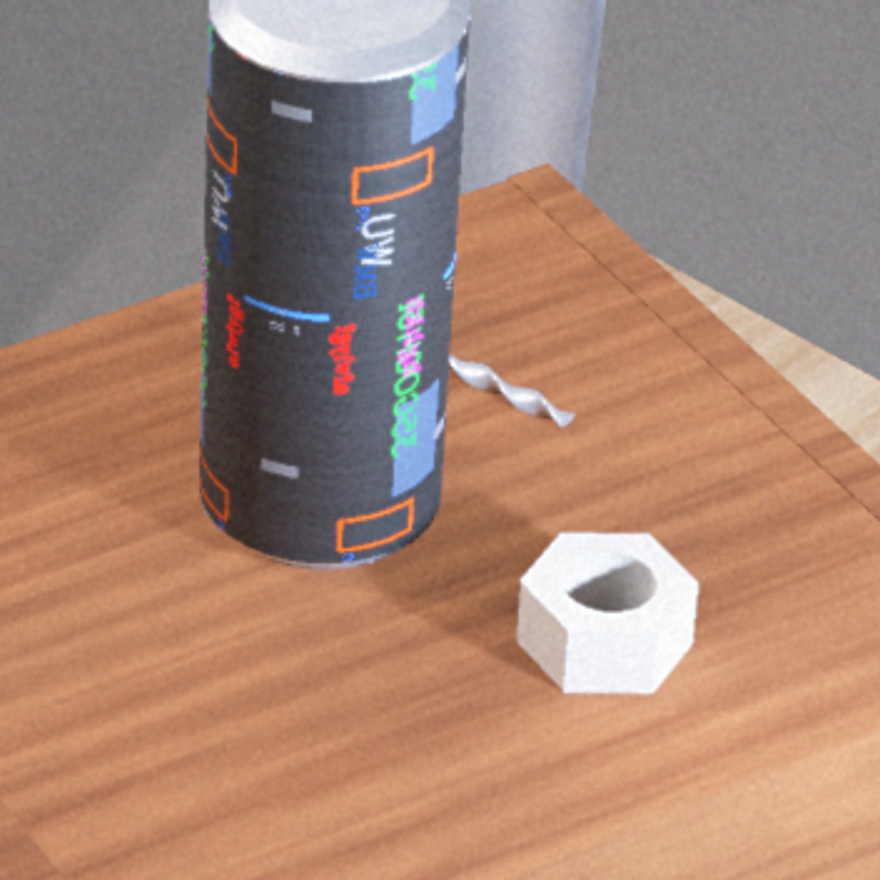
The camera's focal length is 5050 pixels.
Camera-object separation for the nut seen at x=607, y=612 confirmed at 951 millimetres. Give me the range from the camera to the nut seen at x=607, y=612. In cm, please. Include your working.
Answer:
Depth: about 95.1 cm (from the question)
Answer: 95.1 cm
